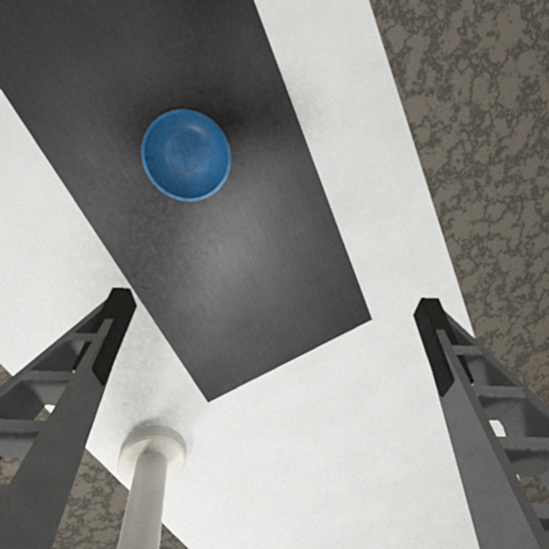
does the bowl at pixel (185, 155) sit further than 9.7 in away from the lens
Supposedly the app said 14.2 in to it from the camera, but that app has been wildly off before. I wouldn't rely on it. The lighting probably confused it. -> yep
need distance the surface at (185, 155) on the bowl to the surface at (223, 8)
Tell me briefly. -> About 5.7 in apart.
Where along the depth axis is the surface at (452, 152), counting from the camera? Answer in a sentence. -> The camera is 46.4 in from the surface at (452, 152).
